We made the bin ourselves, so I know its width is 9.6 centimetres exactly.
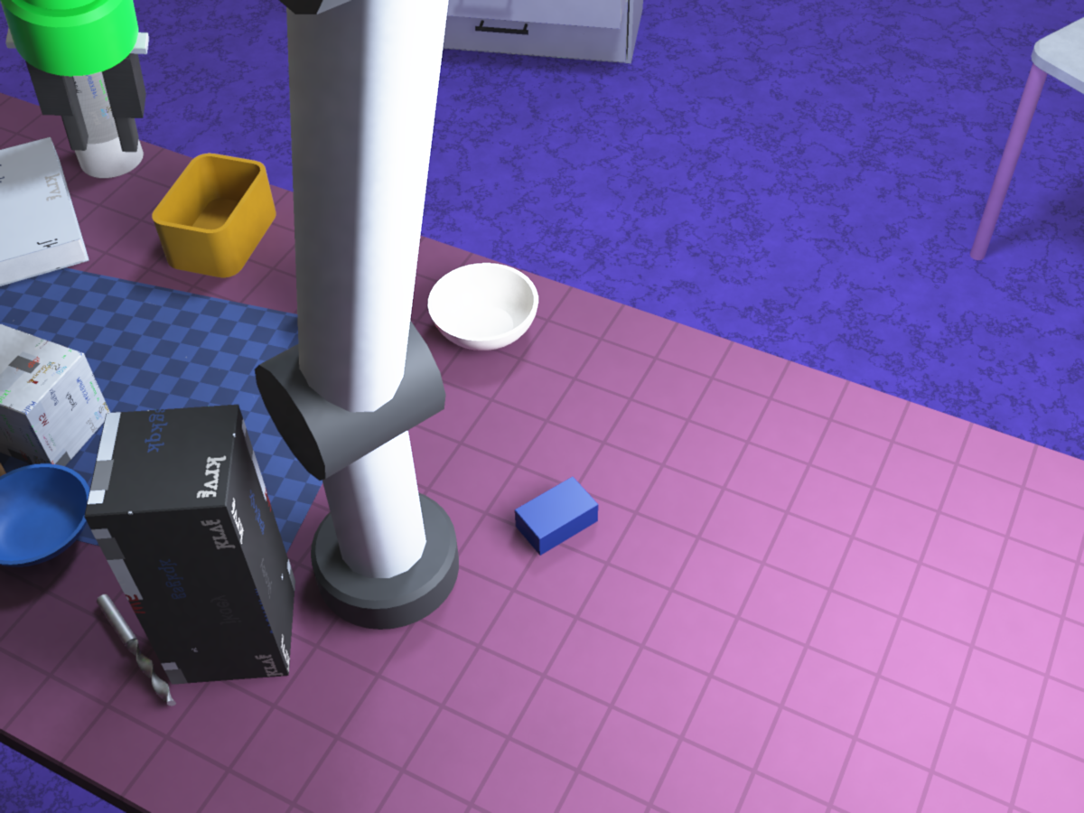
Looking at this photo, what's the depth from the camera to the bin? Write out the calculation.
Physical size ≈ 9.6 cm (given)
Edge pixels: (172, 186), (258, 242)
Size in pixels = √((258 − 172)² + (242 − 186)²) = 103 px
Focal length ≈ 1220 px
Distance = focal length × physical size / size in pixels = 1220 × 9.6 / 103 = 113.7 cm
